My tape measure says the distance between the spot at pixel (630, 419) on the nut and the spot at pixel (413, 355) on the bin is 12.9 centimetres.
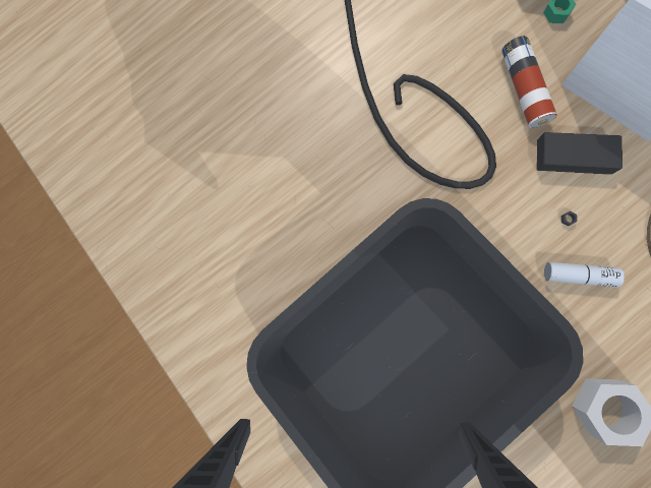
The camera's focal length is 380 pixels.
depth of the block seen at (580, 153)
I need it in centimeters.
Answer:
23.8 centimetres
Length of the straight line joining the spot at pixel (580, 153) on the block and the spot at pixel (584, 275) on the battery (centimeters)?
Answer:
7.9 centimetres
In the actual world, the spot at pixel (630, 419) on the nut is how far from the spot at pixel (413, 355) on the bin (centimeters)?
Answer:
12.9 centimetres
